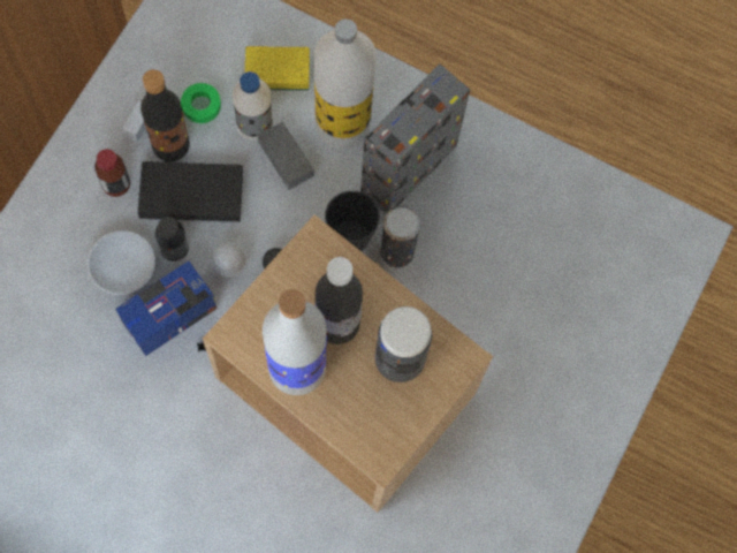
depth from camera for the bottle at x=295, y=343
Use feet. 5.2
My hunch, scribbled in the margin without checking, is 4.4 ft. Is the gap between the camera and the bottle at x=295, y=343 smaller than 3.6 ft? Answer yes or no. no
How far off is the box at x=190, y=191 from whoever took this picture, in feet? 6.8
